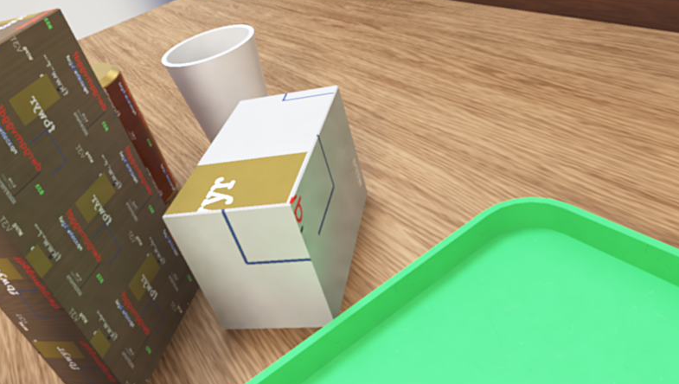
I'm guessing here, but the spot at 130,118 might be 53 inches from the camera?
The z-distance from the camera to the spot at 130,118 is 16 inches.
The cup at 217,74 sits 16 inches from the camera.
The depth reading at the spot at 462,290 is 11 inches.
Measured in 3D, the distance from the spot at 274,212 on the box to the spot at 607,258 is 7 inches.
